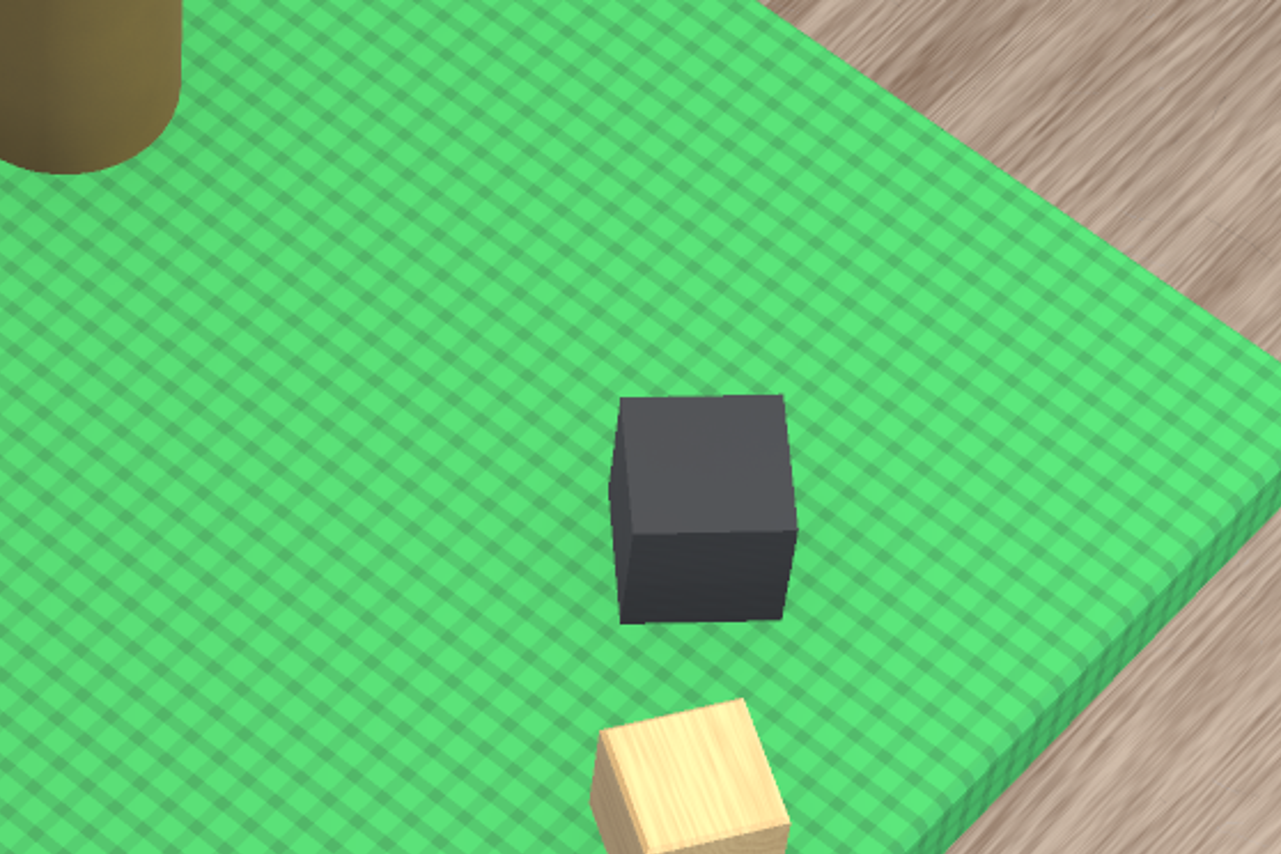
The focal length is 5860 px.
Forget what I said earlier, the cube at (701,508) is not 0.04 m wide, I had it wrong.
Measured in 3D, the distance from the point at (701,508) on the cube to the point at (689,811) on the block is 0.08 m.
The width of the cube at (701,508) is 0.05 m.
